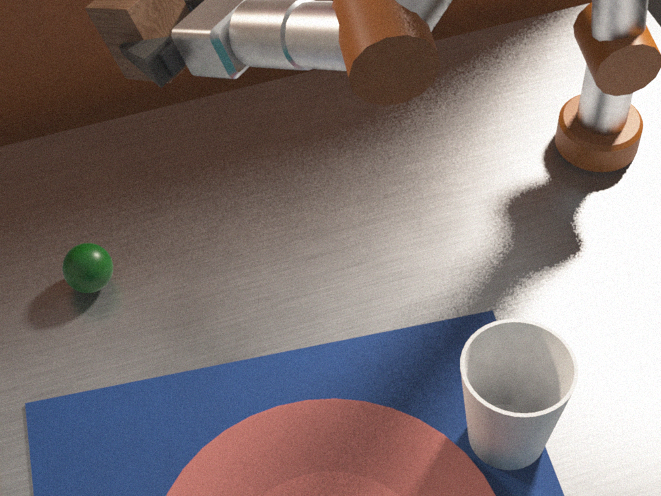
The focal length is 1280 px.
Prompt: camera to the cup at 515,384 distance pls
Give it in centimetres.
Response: 100.1 cm

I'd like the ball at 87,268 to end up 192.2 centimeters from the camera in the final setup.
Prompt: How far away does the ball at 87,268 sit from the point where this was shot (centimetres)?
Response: 107.2 cm

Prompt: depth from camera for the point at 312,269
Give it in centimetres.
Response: 111.7 cm

